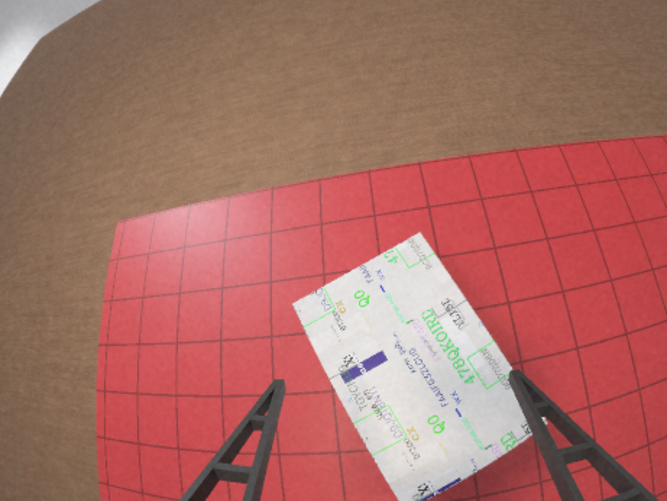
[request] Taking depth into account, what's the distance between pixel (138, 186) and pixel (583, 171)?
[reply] 1740 mm
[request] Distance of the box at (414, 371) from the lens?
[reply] 245 mm
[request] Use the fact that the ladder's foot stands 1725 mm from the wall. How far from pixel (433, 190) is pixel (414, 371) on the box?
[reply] 164 mm
